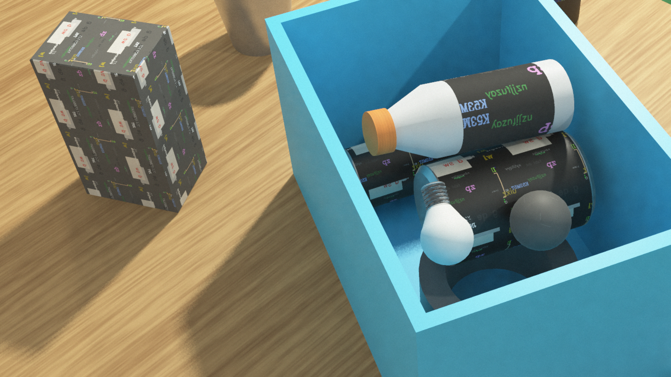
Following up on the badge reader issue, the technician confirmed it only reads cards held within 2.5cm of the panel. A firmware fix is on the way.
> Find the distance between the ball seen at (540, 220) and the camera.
61cm.
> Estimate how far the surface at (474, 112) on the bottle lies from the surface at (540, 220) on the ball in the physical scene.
8.3cm.
